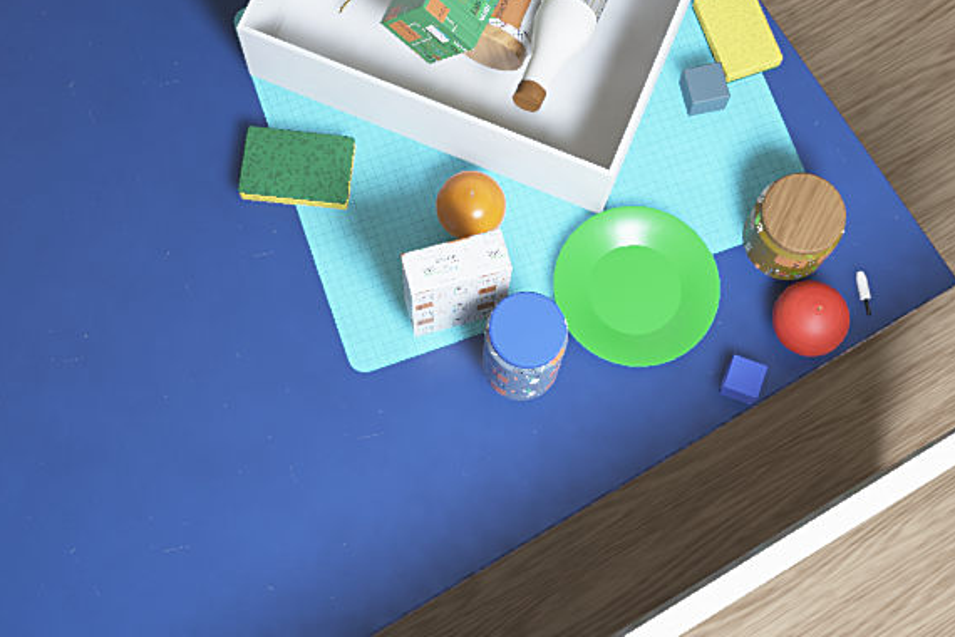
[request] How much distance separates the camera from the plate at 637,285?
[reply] I'd estimate 1.67 m.
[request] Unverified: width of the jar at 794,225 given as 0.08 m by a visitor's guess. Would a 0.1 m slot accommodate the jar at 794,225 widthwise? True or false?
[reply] true
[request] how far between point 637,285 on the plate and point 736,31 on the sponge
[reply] That's roughly 0.29 m.
